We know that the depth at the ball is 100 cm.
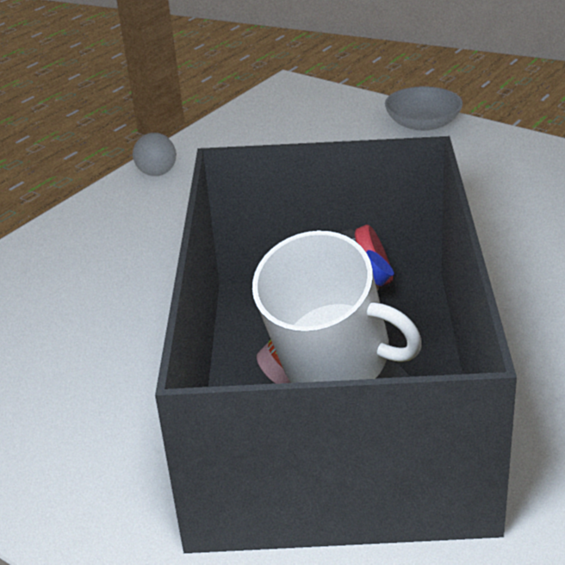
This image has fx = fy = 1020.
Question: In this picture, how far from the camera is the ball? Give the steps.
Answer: Depth ≈ 100.0 cm, as given
There's nothing to calculate: the depth is 100.0 cm.
